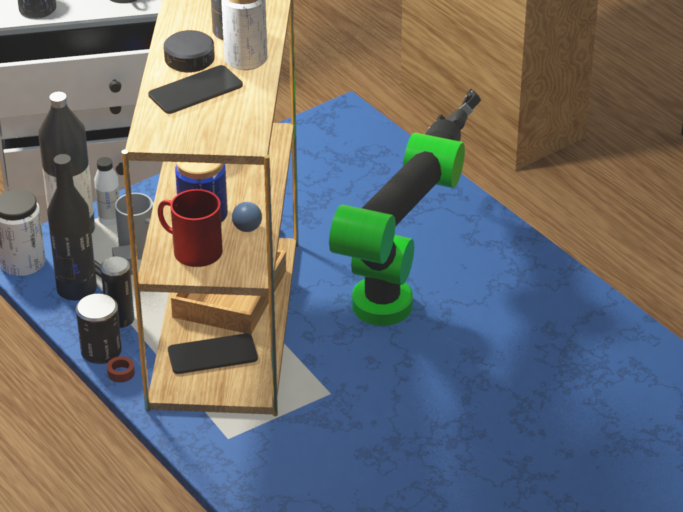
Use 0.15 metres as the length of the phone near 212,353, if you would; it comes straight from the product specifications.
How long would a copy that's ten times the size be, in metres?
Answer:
Going by the figure you gave, it's 1.5 metres.
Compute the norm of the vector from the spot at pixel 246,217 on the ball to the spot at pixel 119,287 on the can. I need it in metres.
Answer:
Straight line: 0.34 metres.
